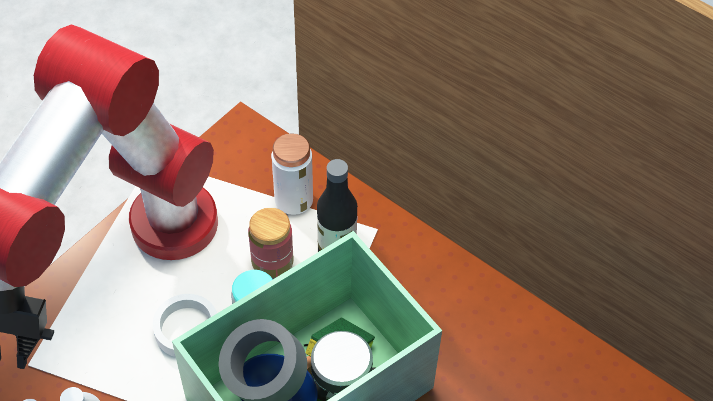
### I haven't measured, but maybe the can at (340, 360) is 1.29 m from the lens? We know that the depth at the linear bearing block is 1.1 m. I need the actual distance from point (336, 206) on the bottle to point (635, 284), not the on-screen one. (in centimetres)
About 54 cm

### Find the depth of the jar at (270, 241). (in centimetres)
About 169 cm

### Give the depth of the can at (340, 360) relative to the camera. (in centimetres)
About 156 cm

